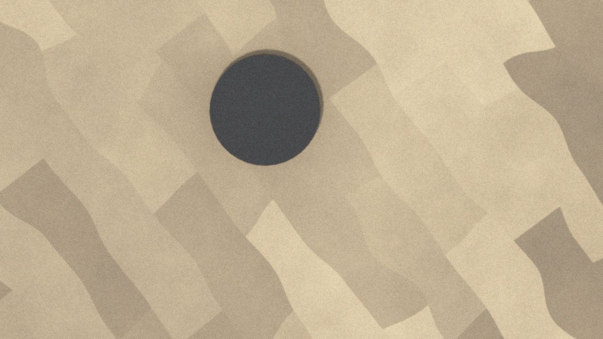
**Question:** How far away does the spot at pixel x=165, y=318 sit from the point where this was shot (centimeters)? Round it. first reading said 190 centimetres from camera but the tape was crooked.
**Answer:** 92 centimetres

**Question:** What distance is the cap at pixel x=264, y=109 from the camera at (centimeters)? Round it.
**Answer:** 90 centimetres

